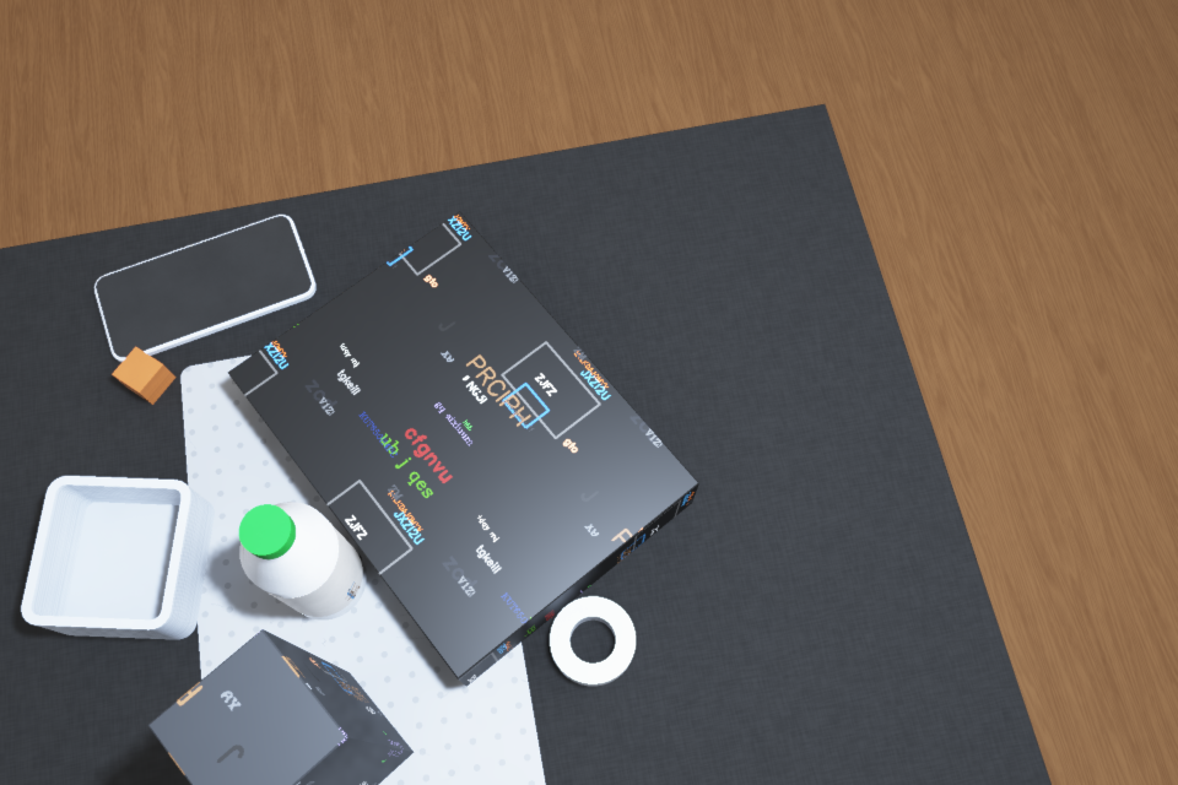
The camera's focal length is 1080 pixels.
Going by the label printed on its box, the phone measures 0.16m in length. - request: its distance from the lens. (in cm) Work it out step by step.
True size = 16.0 cm (as stated)
Opposite edges: (103, 323), (303, 254)
Apparent size = √((303 - 103)² + (323 - 254)²) = 212 px
Distance = focal length · true size / apparent size = 1080 · 16.0 / 212 = 81.5 cm
